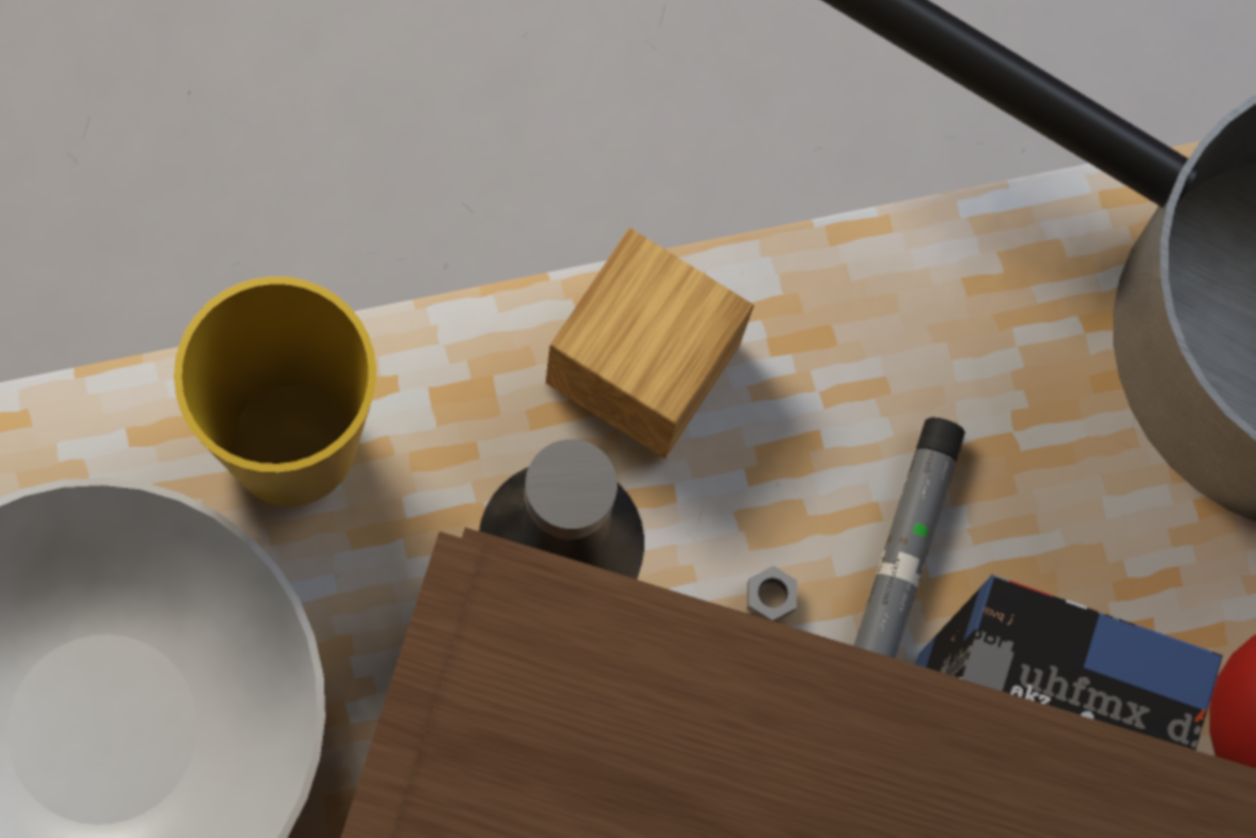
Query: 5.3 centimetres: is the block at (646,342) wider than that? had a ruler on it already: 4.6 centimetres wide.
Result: no
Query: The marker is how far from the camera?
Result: 84.7 centimetres from the camera.
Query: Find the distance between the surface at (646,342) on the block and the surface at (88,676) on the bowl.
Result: Straight line: 19.1 centimetres.
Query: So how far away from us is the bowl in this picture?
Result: 84.1 centimetres from the camera.
